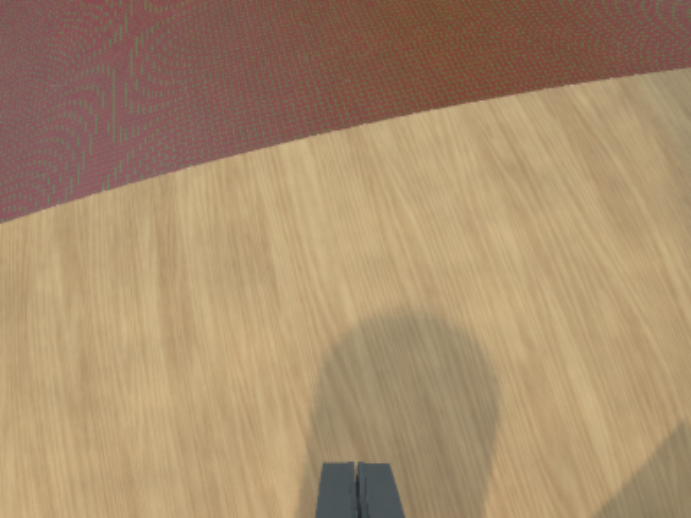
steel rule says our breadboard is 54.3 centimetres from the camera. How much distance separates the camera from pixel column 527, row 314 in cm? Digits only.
30.5
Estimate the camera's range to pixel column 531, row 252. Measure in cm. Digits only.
32.2
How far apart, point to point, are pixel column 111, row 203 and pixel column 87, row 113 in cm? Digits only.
146.8
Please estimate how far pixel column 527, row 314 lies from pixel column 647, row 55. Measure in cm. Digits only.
177.7
